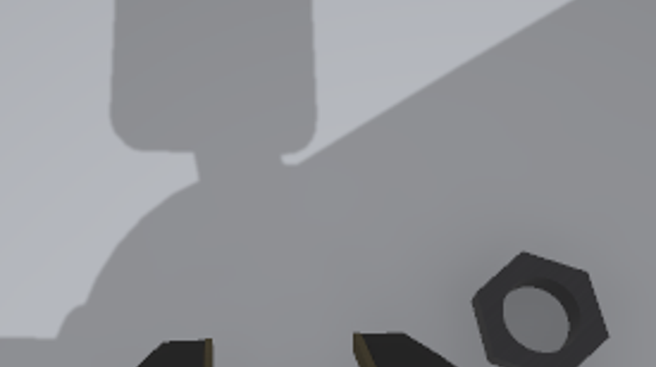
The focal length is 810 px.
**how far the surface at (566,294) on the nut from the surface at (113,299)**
around 86 millimeters

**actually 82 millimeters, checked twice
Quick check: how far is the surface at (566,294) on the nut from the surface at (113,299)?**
82 millimeters

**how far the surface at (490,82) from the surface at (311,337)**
around 61 millimeters

